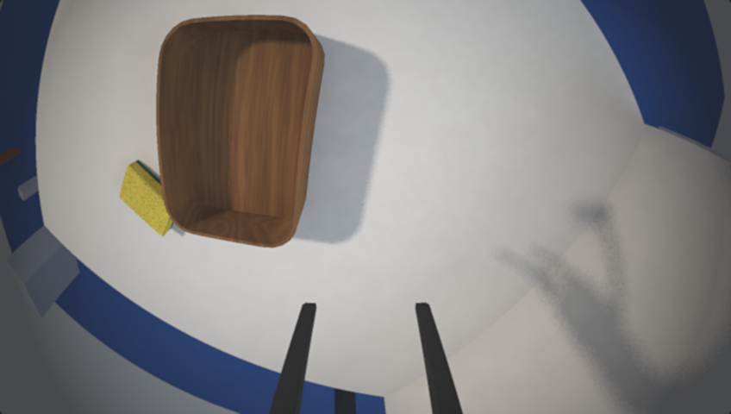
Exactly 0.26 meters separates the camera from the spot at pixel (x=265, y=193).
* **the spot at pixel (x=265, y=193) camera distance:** 0.26 meters
